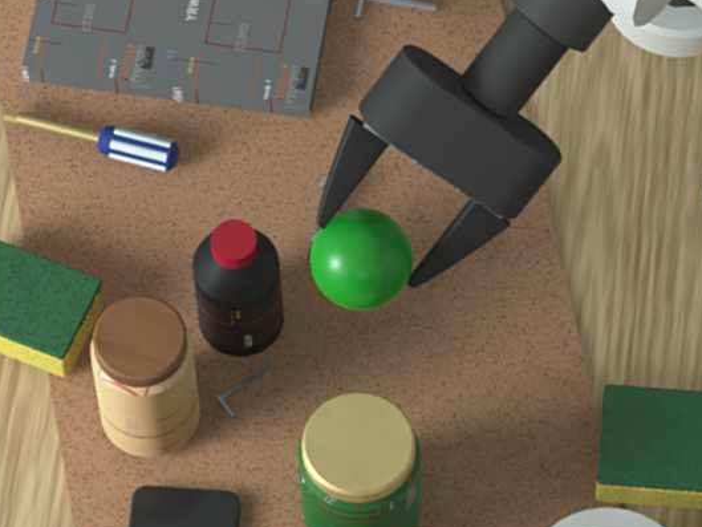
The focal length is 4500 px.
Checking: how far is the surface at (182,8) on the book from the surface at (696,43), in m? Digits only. 0.36
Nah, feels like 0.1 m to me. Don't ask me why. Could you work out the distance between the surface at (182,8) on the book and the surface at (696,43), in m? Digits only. 0.36
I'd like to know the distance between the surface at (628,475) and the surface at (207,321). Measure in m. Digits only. 0.3
